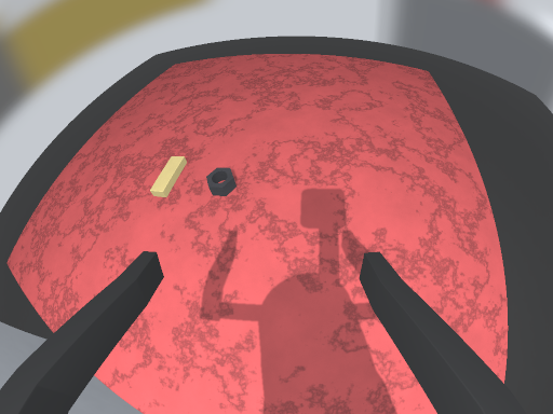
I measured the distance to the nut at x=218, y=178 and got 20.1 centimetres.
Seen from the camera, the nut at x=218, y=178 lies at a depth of 20.1 centimetres.
